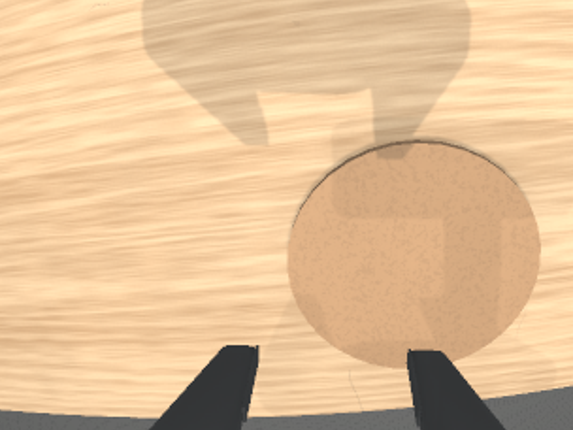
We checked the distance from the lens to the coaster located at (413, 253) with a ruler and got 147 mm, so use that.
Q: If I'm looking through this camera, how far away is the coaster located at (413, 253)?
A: 147 mm
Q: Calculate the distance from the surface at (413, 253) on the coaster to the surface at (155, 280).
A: roughly 74 mm
